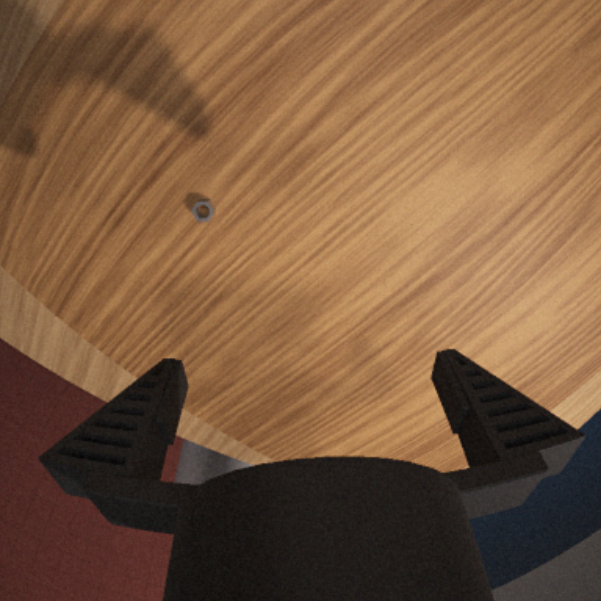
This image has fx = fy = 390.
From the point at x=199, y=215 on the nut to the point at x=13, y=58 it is 13.3 centimetres.
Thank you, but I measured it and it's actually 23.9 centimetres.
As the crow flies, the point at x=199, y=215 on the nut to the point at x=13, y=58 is 23.9 centimetres.
